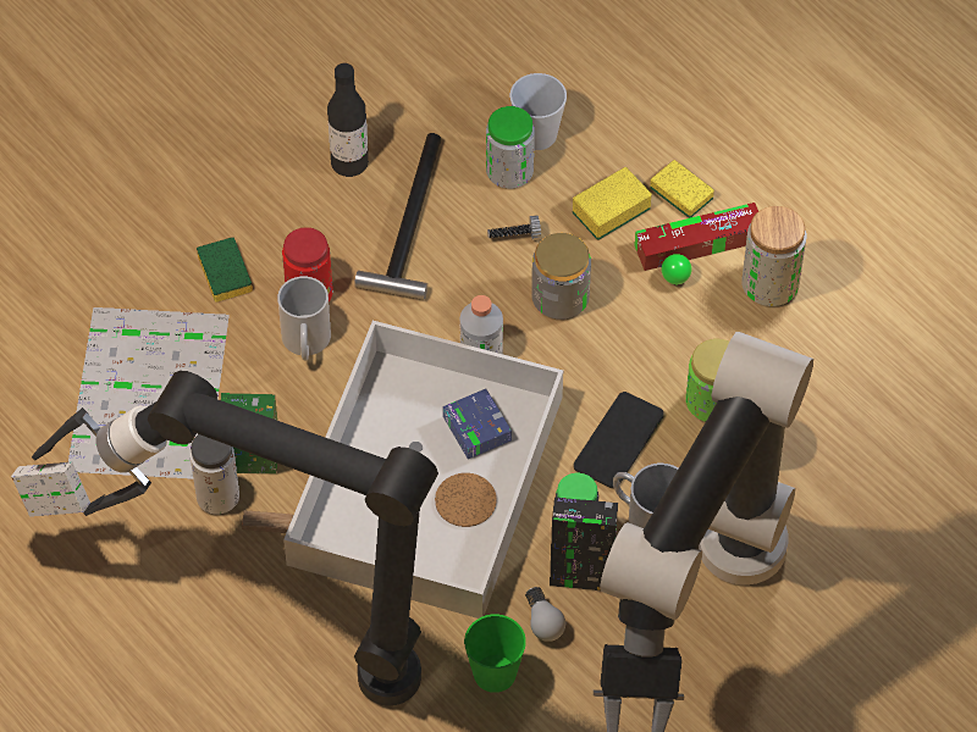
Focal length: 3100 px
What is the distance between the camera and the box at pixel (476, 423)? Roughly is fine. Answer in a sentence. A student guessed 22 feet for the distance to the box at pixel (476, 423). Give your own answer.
That's 15 feet.

